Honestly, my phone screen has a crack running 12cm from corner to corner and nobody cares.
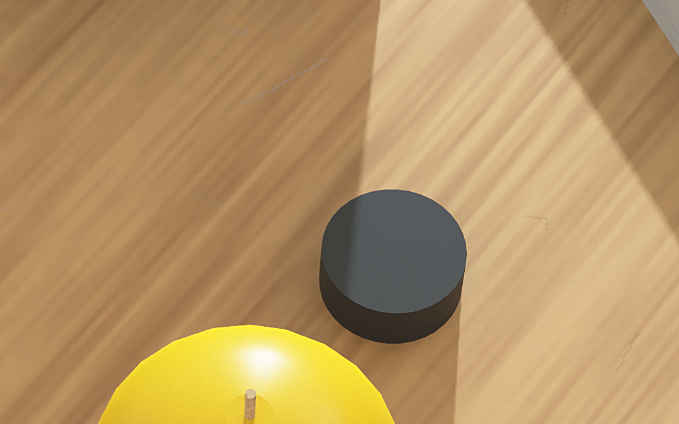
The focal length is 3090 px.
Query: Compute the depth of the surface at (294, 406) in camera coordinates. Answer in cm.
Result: Around 70.7cm.
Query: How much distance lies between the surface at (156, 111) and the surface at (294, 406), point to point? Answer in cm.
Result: Around 15cm.
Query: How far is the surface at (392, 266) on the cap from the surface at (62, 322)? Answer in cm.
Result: Around 8.7cm.
